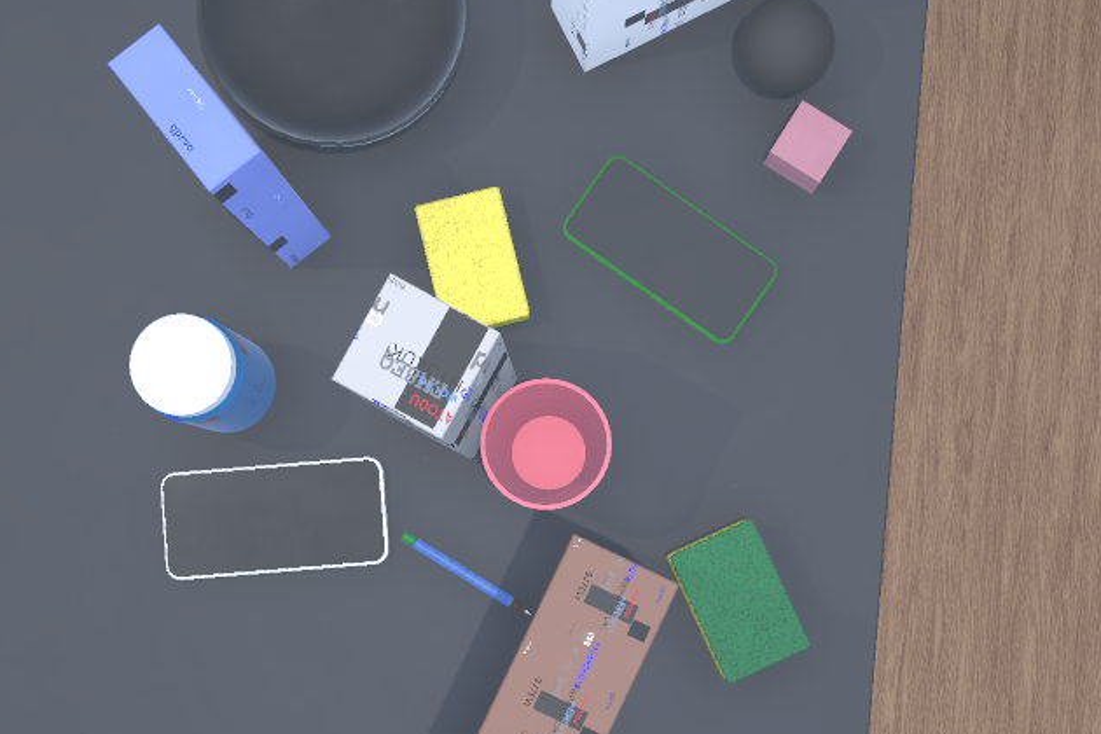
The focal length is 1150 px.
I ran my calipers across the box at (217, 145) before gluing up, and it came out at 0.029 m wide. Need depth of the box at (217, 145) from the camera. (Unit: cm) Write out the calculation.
Actual size ≈ 2.9 cm (your figure)
Opposite edges: (193, 171), (244, 129)
Apparent size = sqrt((244 - 193)^2 + (171 - 129)^2) = 66 px
Depth = focal length * actual size / apparent size = 1150 * 2.9 / 66 = 50.5 cm
